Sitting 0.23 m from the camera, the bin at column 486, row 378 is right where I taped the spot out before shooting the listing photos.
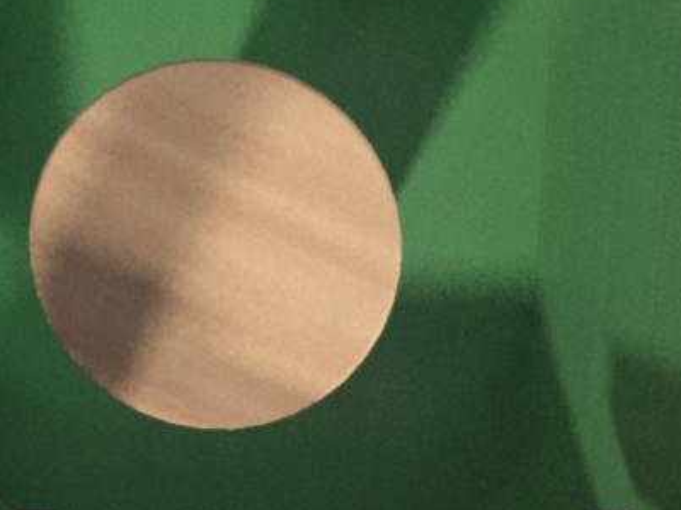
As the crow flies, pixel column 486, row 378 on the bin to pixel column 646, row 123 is 0.11 m.
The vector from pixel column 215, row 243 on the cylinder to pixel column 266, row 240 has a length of 0.01 m.
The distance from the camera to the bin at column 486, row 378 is 0.23 m.
